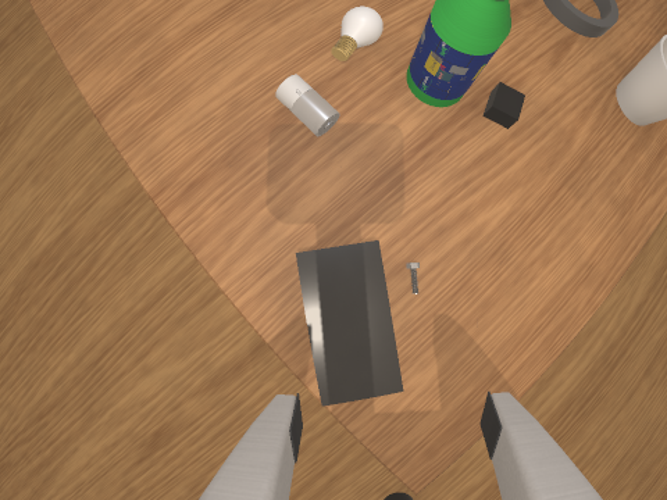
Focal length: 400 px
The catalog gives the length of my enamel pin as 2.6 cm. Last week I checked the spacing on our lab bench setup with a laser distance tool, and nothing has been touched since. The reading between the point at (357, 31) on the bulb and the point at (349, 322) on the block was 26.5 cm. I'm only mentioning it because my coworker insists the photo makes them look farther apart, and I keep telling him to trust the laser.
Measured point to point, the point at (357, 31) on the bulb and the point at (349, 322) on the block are 26.5 cm apart.
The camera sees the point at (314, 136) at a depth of 36.6 cm.
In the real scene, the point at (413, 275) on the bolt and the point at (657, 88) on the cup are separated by 33.8 cm, point to point.
